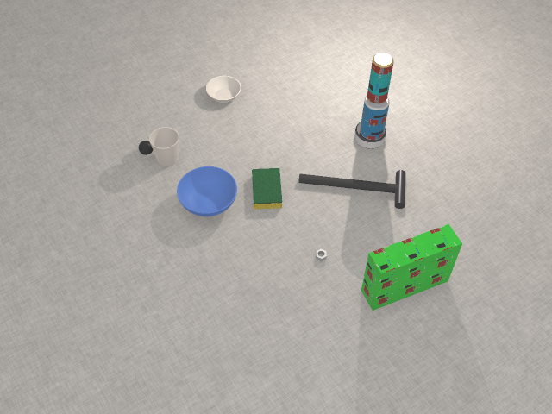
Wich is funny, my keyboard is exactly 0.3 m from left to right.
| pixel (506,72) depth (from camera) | 2.21 m. |
